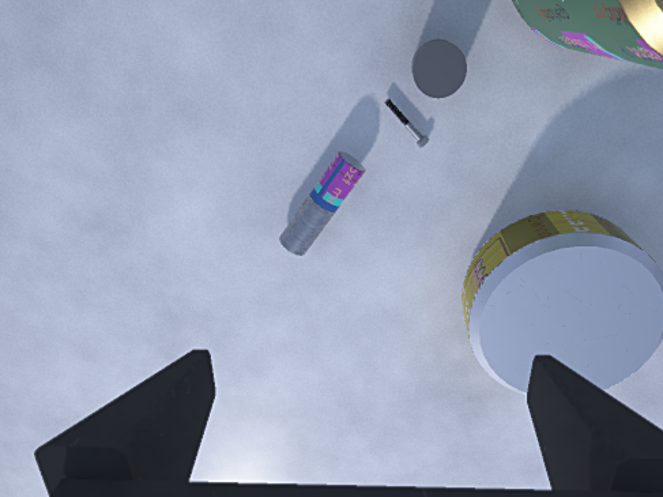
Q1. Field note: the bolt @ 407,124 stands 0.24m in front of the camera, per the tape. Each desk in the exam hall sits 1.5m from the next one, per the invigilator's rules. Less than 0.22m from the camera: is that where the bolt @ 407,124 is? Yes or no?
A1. No

